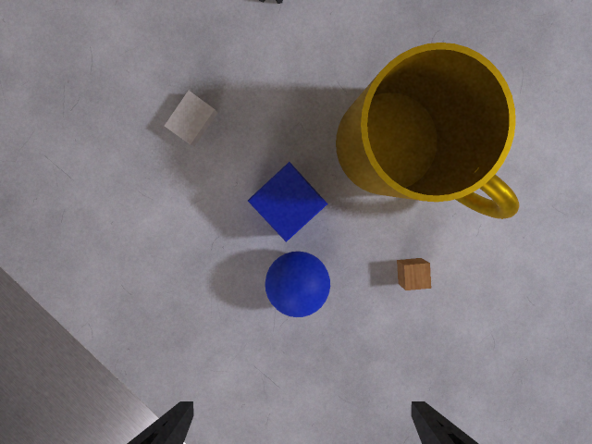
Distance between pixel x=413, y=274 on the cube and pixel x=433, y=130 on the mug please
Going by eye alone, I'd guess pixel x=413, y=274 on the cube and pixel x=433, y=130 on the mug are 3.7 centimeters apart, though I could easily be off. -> 9.8 centimeters.
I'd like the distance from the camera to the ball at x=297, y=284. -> 23.5 centimeters.
